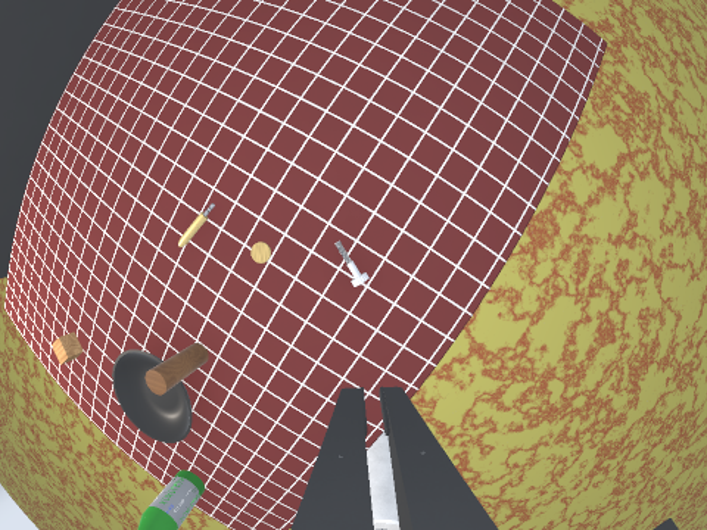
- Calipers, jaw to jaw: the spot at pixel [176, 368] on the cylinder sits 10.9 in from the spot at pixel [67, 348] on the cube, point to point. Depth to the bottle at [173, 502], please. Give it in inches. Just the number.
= 12.6
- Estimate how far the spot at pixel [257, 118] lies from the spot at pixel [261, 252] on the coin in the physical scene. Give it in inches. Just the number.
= 6.2
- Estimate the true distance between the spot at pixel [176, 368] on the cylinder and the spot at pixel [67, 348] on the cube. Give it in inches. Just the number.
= 10.9
